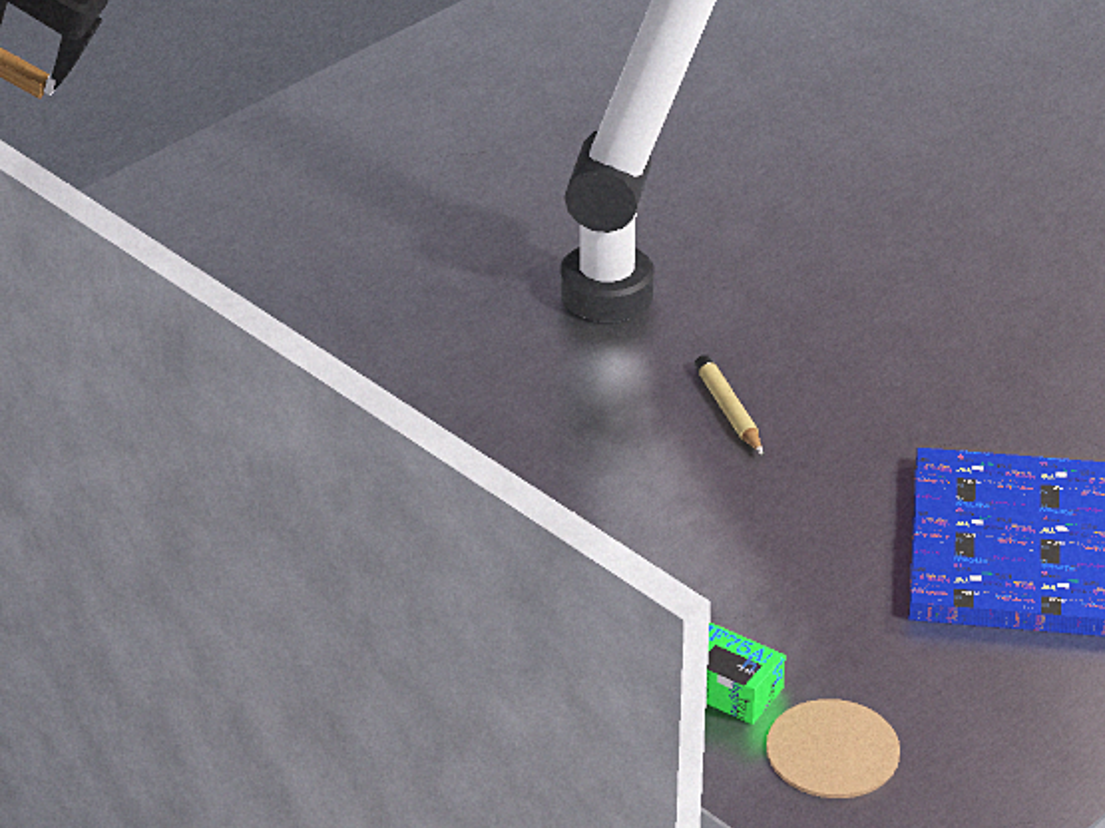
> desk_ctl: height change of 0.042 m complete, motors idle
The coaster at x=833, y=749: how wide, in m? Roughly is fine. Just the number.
0.1
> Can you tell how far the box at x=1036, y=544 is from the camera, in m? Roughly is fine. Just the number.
2.3
